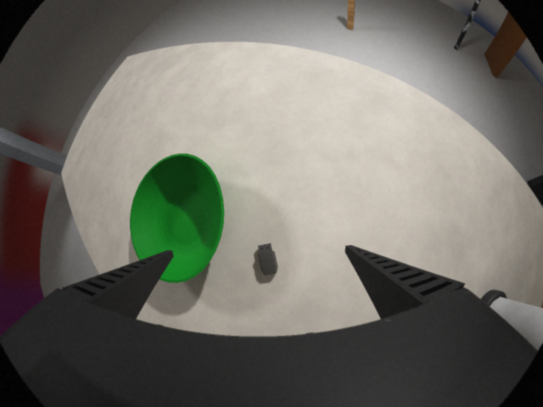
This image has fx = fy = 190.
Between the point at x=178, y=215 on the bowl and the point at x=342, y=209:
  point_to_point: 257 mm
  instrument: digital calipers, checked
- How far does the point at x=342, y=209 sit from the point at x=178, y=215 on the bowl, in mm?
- 257 mm.
